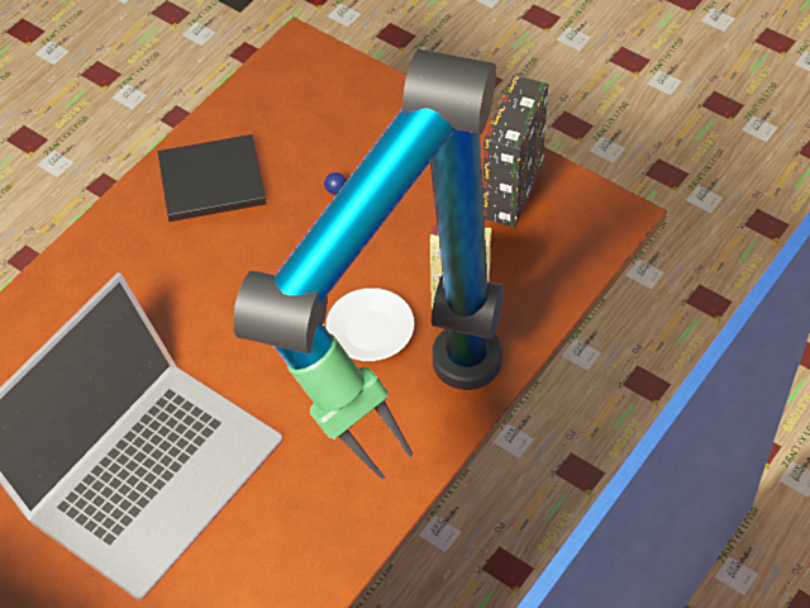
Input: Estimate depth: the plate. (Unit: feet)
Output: 8.4
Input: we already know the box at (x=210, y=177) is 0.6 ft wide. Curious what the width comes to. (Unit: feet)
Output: 0.6
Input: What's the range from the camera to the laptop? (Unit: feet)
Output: 8.7
